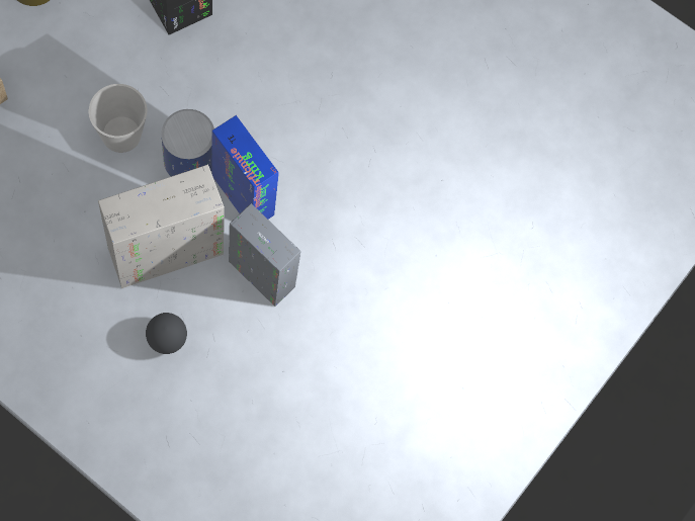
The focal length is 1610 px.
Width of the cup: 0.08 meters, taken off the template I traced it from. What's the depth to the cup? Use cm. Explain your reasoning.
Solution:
Physical span = 8.0 cm, as given
Edge pixels: (90, 118), (145, 118)
Apparent span = 145 - 90 = 55 px
Depth = focal length * physical span / apparent span = 1610 * 8.0 / 55 = 234.2 cm
